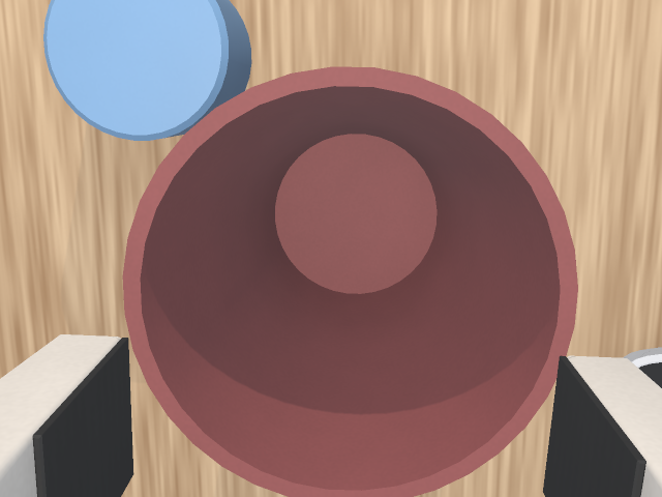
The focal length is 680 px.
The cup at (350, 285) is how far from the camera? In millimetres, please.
206
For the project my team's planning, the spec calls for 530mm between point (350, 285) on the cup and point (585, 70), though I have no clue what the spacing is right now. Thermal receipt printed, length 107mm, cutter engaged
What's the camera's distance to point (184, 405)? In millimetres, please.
122
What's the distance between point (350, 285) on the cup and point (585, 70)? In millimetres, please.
92
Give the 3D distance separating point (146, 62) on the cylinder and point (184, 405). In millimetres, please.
85
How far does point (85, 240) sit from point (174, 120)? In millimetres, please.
66
